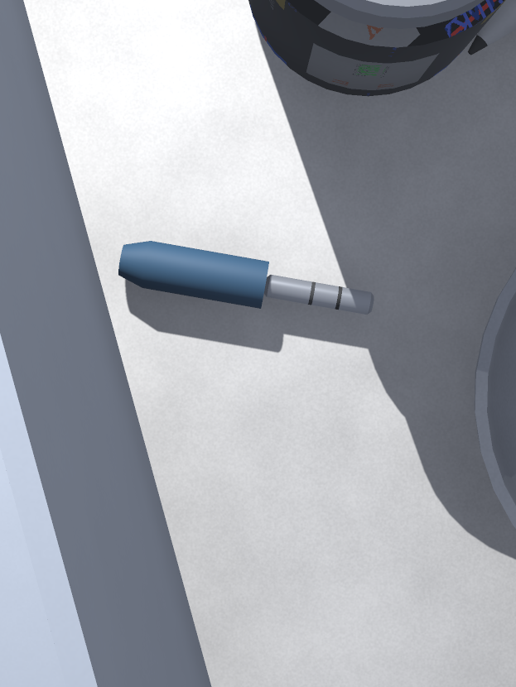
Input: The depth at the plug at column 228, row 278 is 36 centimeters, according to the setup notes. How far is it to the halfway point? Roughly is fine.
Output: 18 centimeters
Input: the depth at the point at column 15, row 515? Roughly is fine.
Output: ~37 centimeters
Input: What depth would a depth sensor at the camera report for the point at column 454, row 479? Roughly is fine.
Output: ~38 centimeters
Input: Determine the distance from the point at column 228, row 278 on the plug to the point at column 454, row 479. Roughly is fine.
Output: ~8 centimeters
